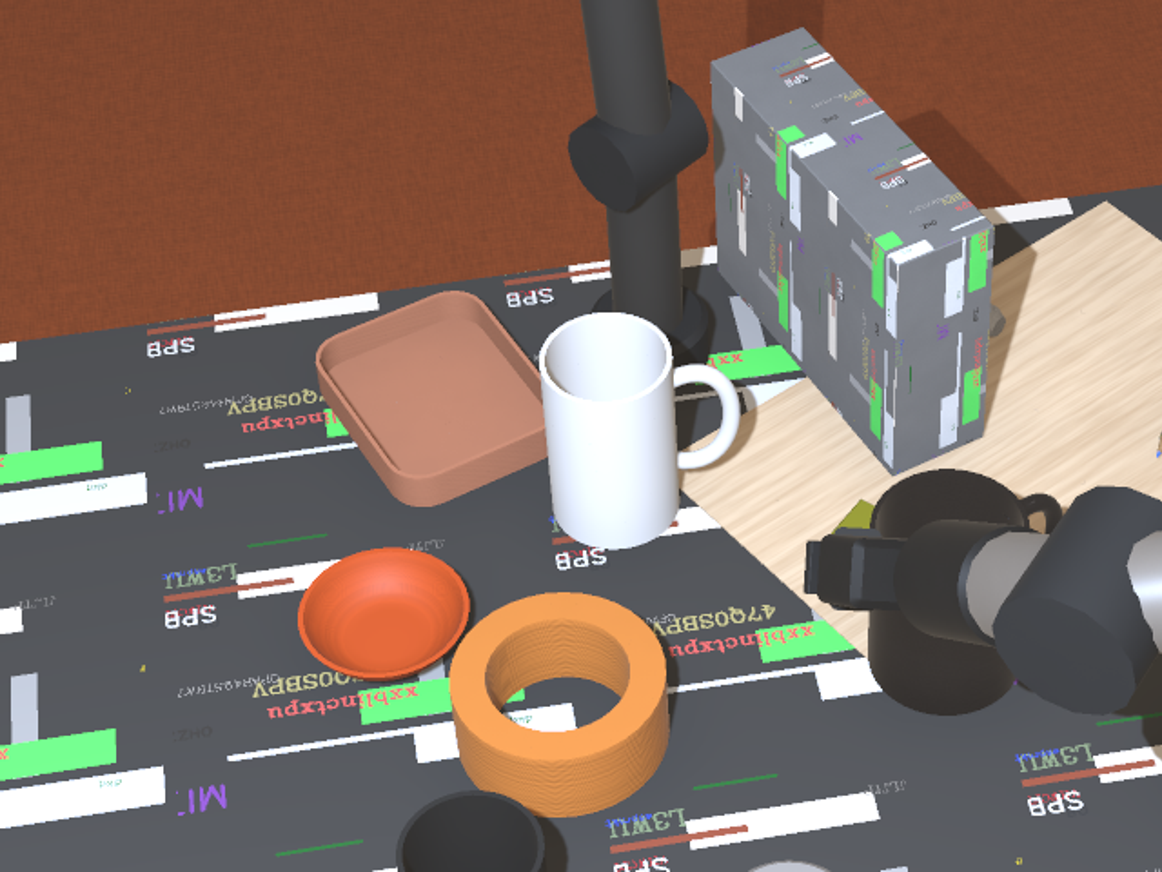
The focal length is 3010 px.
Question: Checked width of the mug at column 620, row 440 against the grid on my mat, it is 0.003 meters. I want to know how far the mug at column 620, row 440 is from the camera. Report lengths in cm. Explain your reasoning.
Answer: 0.003 meters can't be right, so I'll go by the picture.
Real size ≈ 11.0 cm
Opposite edges: (547, 436), (739, 418)
Size in pixels = √((739 − 547)² + (436 − 418)²) = 193 px
Depth = focal length × real size / size in pixels = 3010 × 11.0 / 193 = 171.6 cm
